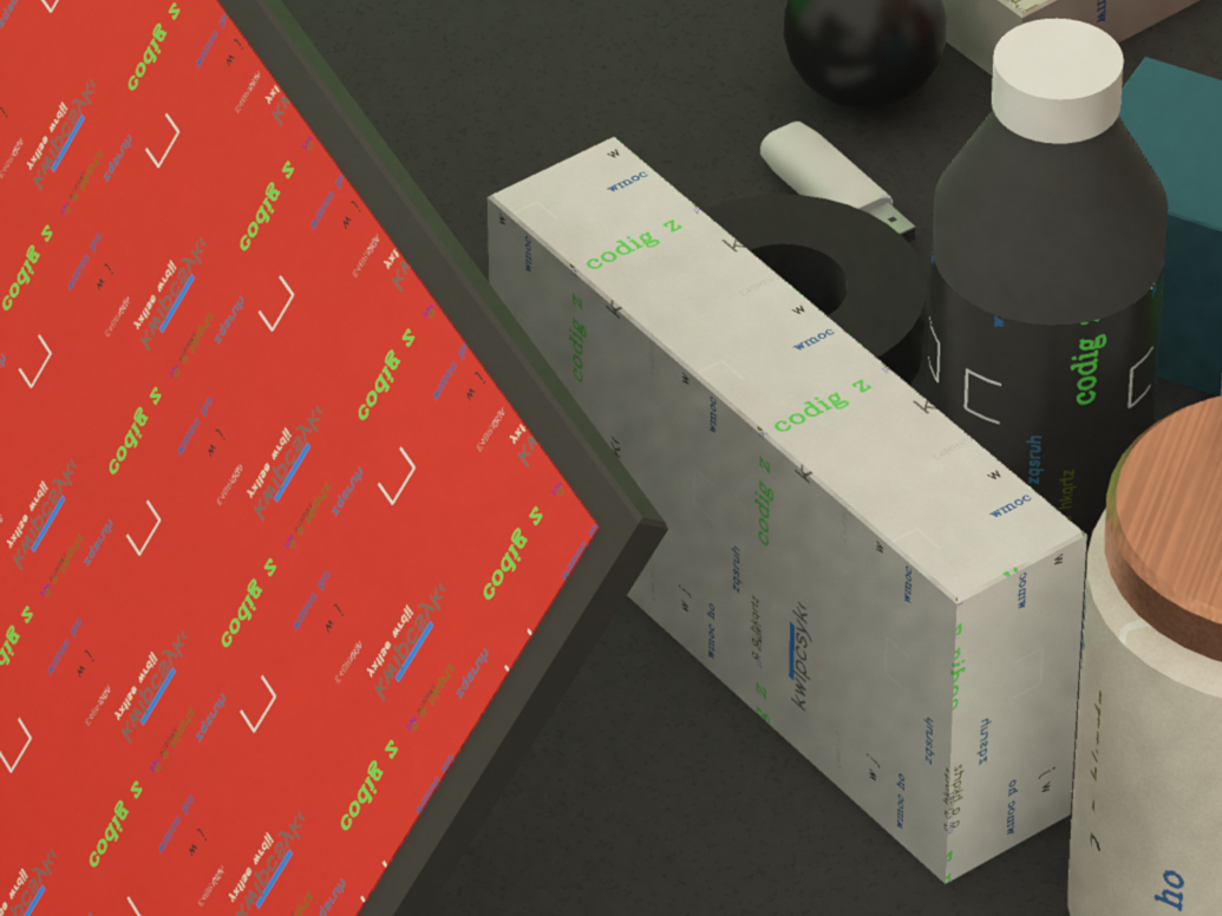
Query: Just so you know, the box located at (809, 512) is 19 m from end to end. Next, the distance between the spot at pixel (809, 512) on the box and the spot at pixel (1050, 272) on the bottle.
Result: Roughly 8 cm
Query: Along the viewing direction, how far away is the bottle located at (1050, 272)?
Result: Roughly 155 cm
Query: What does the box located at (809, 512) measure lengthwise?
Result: It looks closer to 19 cm, so I'd double-check that 19 m.
